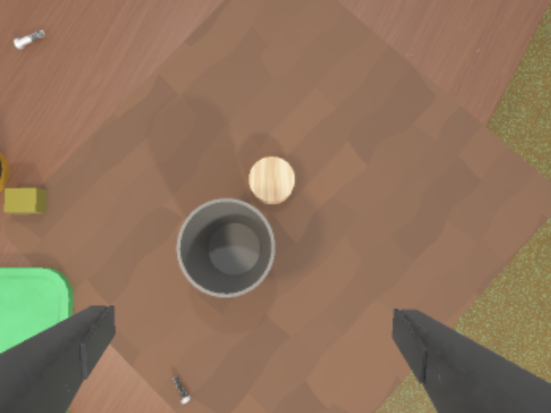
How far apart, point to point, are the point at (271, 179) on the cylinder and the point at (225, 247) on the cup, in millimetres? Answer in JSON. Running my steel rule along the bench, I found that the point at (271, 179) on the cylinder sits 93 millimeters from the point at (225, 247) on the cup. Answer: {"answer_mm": 93}
